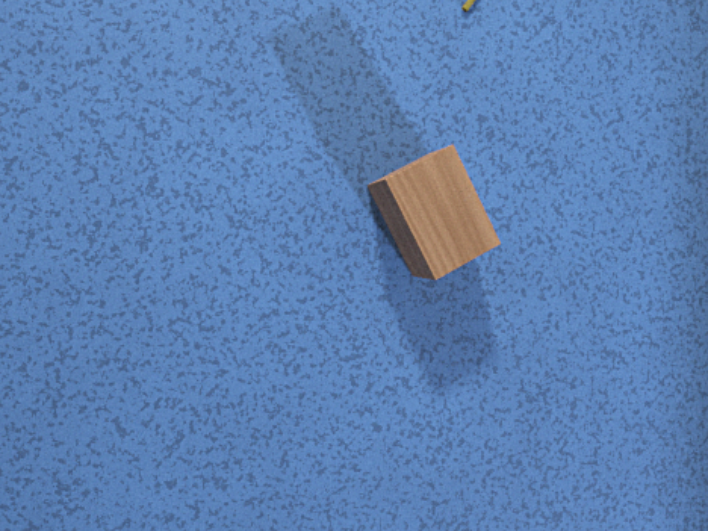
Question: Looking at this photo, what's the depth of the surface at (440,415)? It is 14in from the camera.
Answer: 14in

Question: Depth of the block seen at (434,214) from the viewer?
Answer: 12.4in

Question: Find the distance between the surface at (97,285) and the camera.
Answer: 12.7in

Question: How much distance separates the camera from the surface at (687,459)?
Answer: 15.1in

